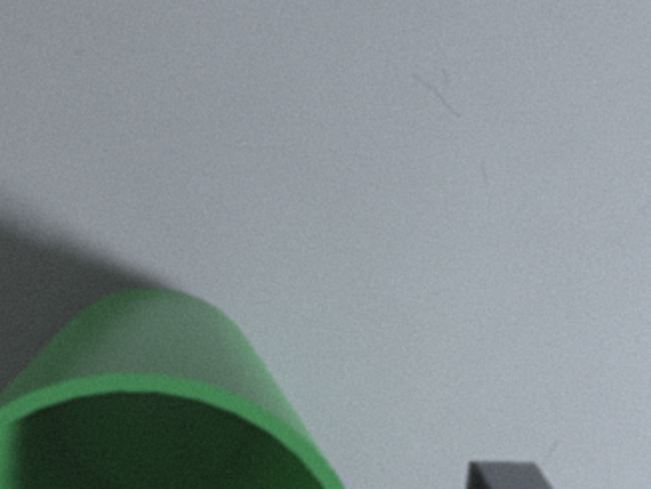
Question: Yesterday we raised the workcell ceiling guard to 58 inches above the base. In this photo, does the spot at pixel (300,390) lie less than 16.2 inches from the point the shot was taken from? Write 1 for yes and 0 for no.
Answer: 1

